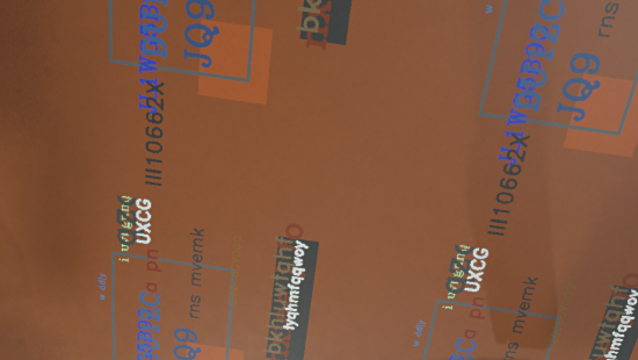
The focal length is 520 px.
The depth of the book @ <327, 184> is 98 mm.
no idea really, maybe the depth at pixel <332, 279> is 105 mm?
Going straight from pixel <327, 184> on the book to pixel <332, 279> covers 20 mm.
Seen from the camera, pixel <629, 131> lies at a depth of 90 mm.
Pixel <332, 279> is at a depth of 104 mm.
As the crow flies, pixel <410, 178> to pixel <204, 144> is 39 mm.
